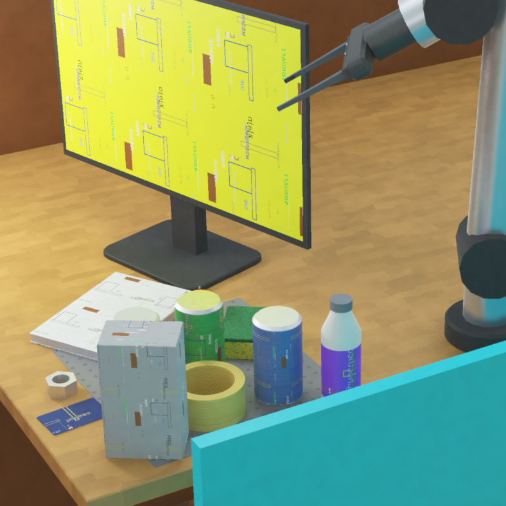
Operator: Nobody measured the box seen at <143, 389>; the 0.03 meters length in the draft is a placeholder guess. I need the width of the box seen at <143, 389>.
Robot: 0.11 meters
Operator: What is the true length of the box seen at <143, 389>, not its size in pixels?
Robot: 0.18 meters
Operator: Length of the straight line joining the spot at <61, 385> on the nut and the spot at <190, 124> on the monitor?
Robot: 0.48 meters
